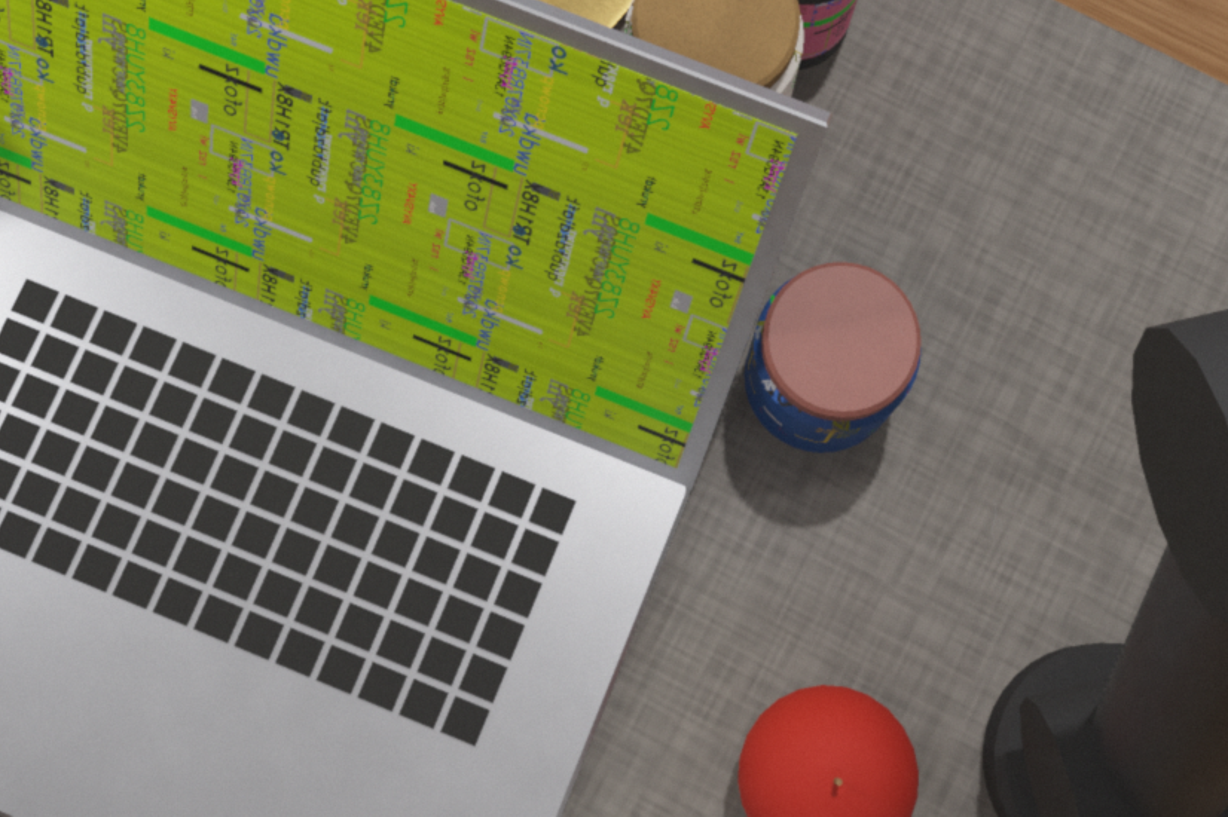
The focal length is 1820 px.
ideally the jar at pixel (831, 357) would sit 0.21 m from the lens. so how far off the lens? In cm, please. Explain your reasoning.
Real span: about 6.5 cm
Edges: (759, 321), (906, 395)
Apparent span = sqrt((906 - 759)^2 + (395 - 321)^2) = 165 px
Distance = focal length * real span / apparent span = 1820 * 6.5 / 165 = 71.7 cm
